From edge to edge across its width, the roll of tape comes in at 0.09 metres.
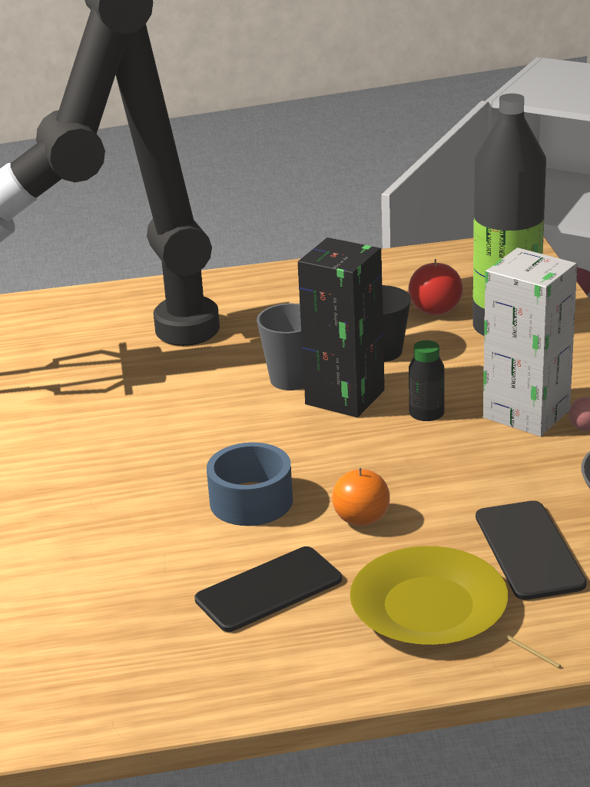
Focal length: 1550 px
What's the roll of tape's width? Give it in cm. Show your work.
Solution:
True span = 9.0 cm, as given
Answer: 9.0 cm
